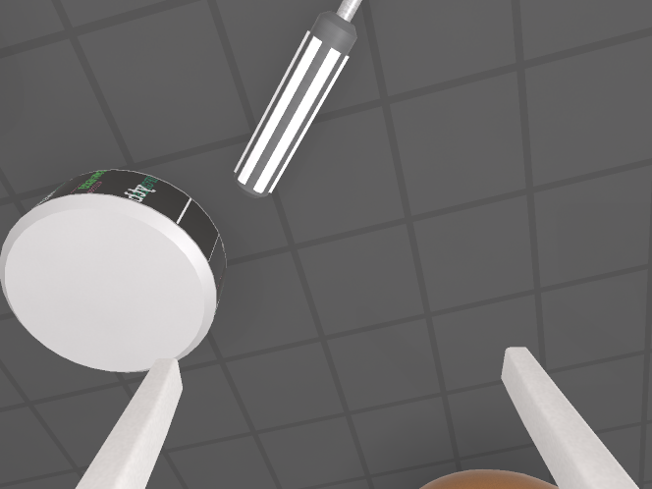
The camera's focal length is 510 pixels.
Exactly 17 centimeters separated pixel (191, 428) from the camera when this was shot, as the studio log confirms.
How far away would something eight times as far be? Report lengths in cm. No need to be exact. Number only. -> 136
